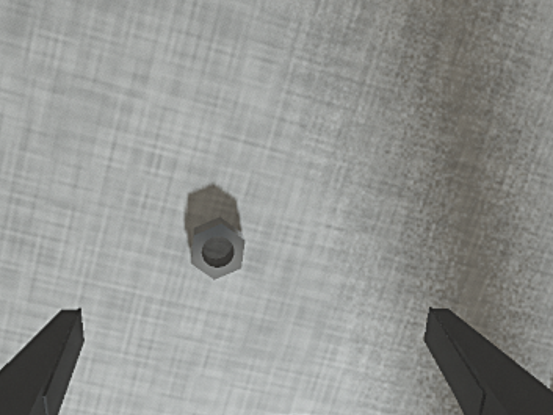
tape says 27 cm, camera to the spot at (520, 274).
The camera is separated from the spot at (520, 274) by 27 cm.
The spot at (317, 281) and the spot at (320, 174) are 4.9 cm apart.
